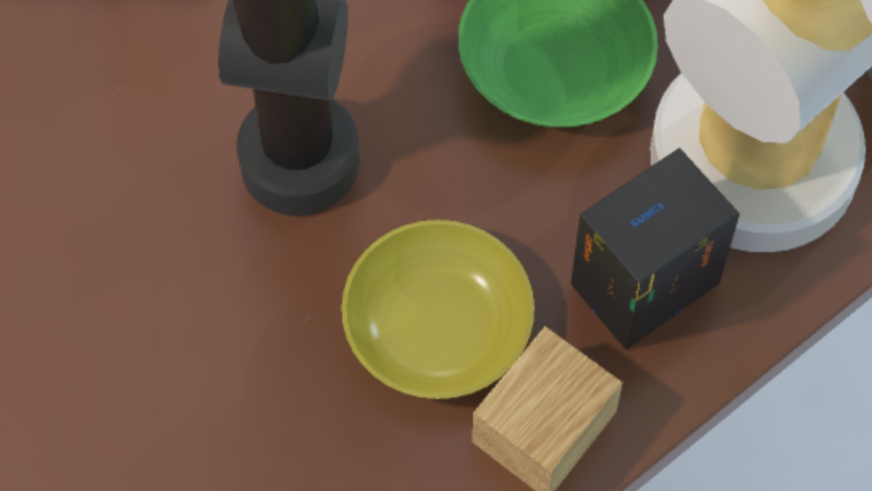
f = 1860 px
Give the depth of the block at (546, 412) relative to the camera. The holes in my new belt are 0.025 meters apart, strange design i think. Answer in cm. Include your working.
Actual size ≈ 6.2 cm
Edge pixels: (504, 378), (589, 445)
Size in pixels = √((589 - 504)² + (445 - 378)²) = 108 px
Distance = focal length · actual size / size in pixels = 1860 · 6.2 / 108 = 106.8 cm
